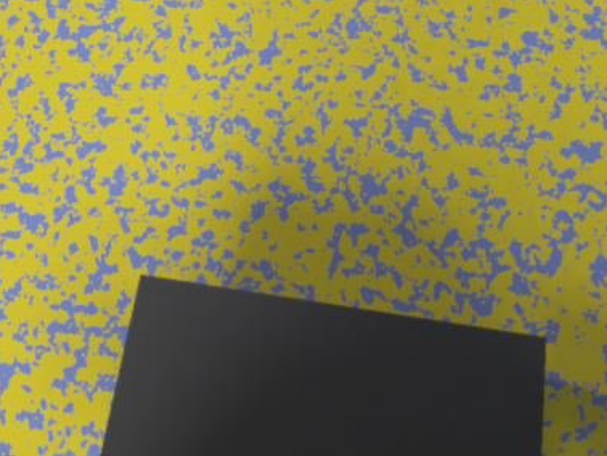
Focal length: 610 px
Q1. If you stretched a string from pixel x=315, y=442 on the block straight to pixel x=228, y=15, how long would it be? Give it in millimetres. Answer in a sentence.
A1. Pixel x=315, y=442 on the block and pixel x=228, y=15 are 131 millimetres apart.

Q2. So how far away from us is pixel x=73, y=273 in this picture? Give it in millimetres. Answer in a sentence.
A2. The distance between the lens and pixel x=73, y=273 is 163 millimetres.

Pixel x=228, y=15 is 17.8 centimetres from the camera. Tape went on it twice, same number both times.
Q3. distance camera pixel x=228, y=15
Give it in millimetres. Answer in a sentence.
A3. Pixel x=228, y=15 sits 178 millimetres from the camera.

